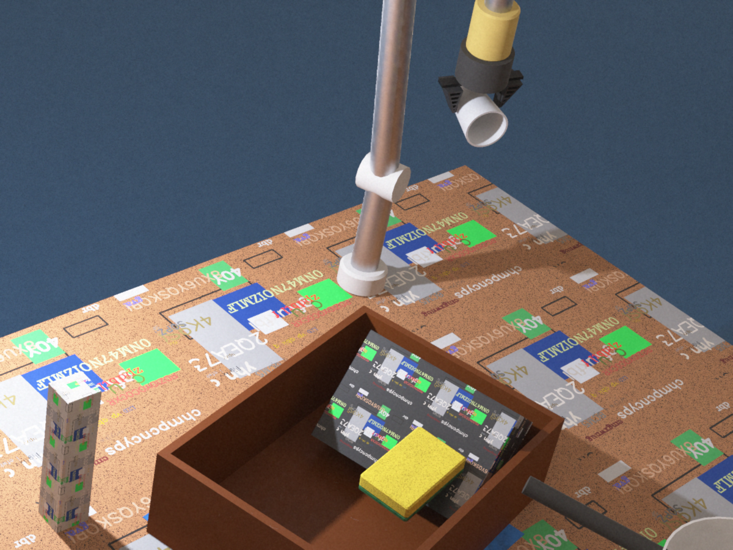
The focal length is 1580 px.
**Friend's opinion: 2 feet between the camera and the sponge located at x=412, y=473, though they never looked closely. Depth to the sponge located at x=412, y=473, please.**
6 feet

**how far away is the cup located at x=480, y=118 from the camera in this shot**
8 feet

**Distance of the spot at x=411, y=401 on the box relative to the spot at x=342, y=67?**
9 feet

